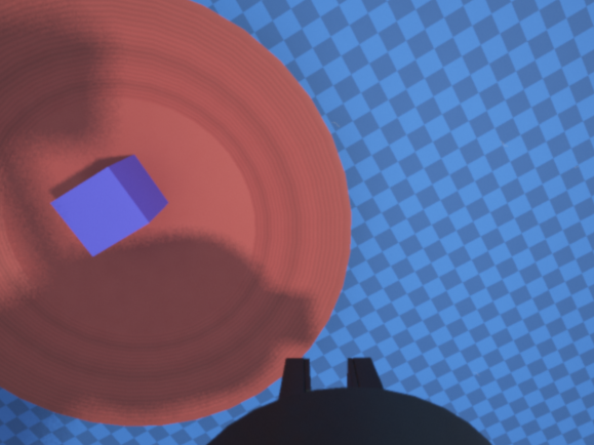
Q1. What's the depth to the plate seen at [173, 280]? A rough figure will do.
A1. 0.22 m

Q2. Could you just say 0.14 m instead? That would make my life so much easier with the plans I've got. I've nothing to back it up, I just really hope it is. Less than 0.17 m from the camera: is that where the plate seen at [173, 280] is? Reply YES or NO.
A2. NO

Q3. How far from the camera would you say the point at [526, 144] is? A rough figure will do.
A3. 0.2 m

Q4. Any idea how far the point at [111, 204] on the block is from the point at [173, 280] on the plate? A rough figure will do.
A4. 0.06 m

